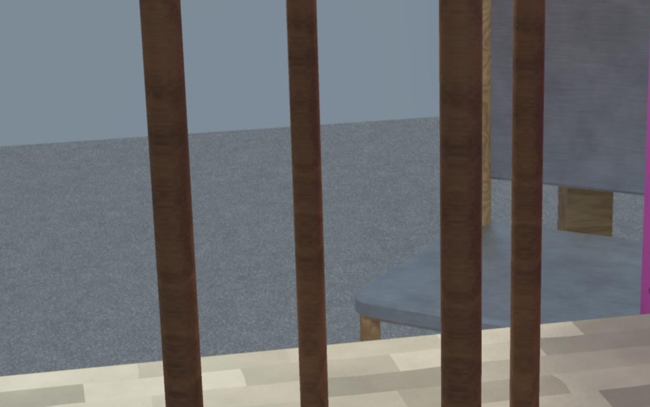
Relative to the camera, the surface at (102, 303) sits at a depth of 3.224m.
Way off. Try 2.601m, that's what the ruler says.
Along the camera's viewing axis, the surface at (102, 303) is 2.601m out.
